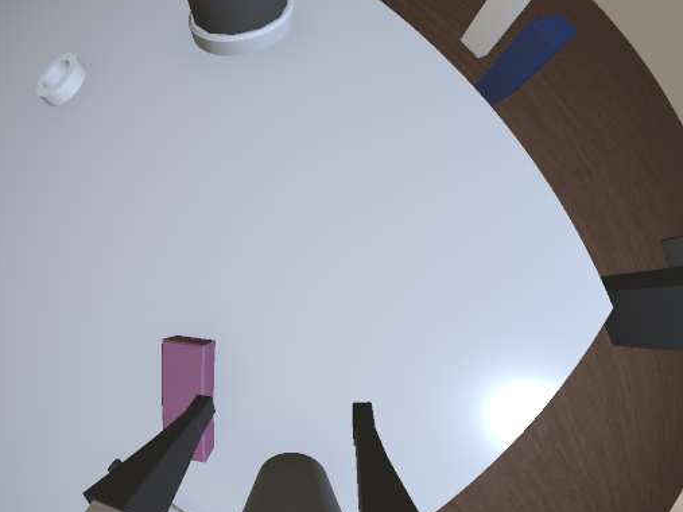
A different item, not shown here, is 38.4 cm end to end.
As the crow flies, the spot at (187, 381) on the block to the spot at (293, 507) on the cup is 8.8 cm.
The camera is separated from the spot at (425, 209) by 21.1 cm.
